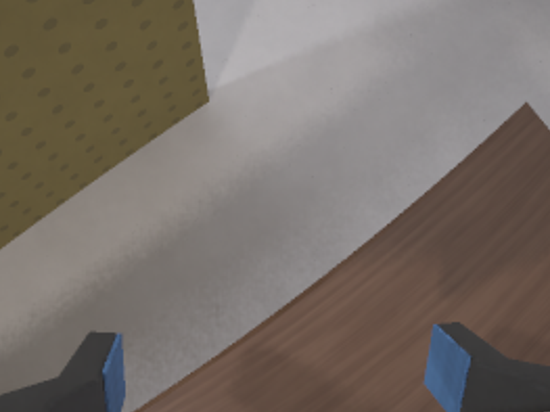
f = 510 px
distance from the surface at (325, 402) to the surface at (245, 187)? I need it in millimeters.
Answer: 666
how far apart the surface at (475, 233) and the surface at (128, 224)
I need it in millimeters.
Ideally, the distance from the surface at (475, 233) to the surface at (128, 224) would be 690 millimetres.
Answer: 691
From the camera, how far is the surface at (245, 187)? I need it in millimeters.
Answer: 844
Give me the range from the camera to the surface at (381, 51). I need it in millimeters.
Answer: 924
